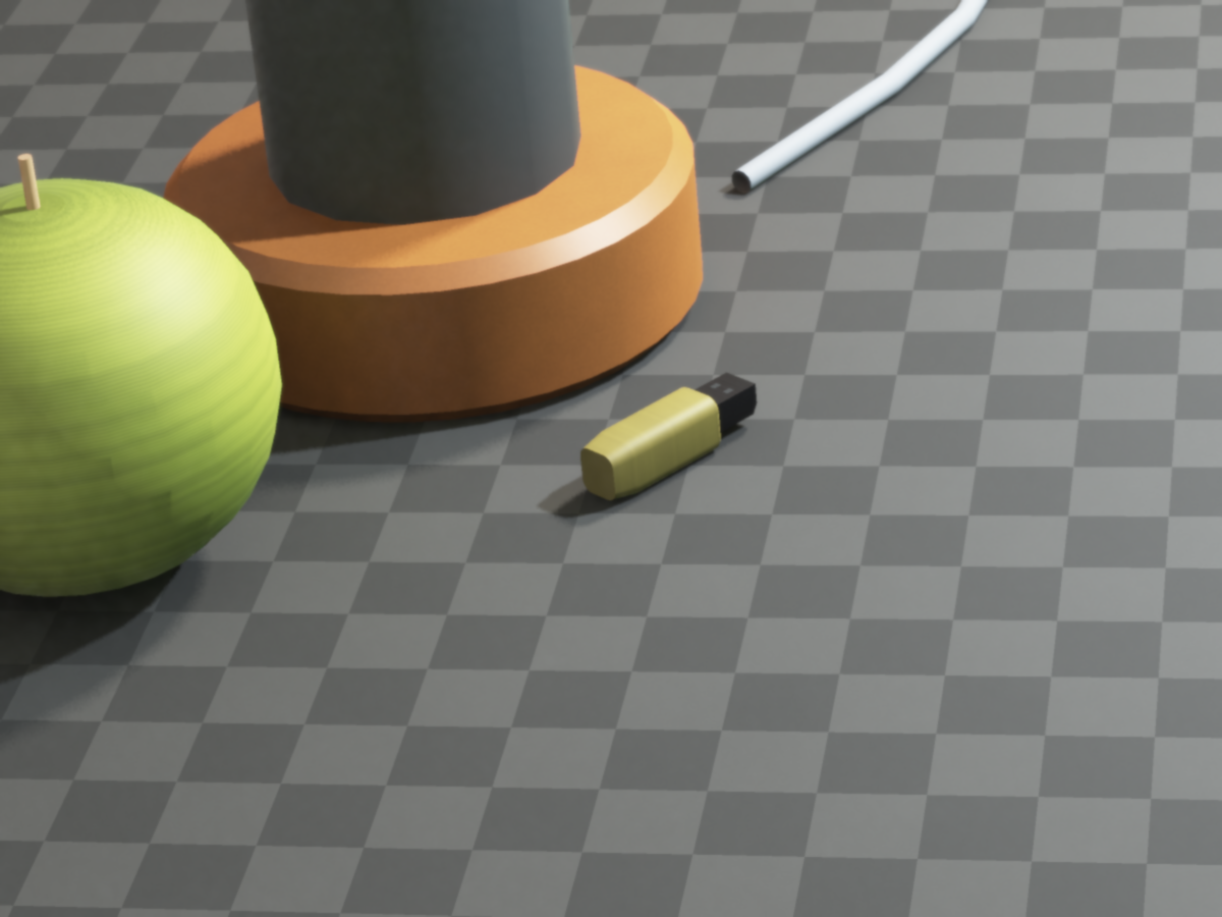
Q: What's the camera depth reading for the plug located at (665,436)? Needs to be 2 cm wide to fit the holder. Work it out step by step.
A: Actual size ~ 1.3 cm
Endpoints: (653, 404), (686, 464)
Size in pixels = sqrt((686 - 653)**2 + (464 - 404)**2) = 68 px
Focal length ~ 3970 px
Depth = focal length * actual size / size in pixels = 3970 * 1.3 / 68 = 75.9 cm
